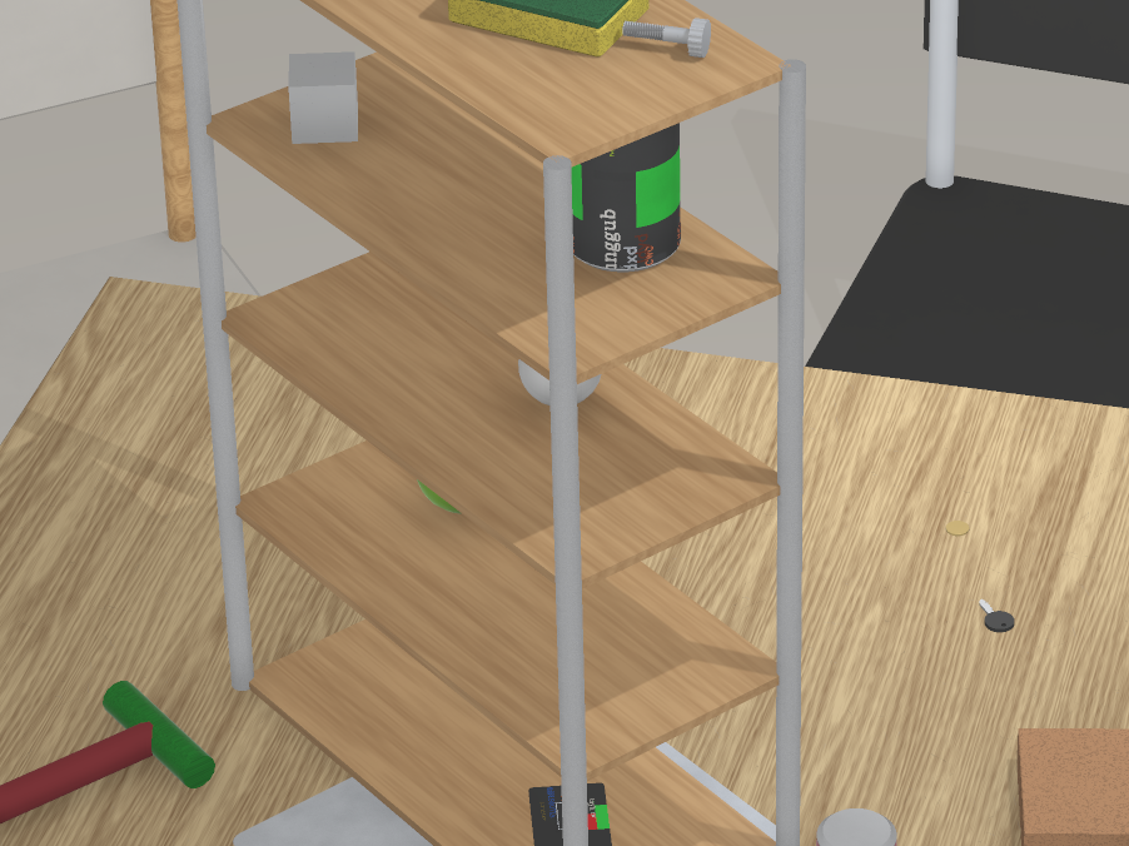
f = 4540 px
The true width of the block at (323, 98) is 0.04 meters.
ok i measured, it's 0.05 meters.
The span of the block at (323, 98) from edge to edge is 0.05 meters.
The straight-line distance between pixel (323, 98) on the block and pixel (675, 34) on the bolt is 0.35 meters.
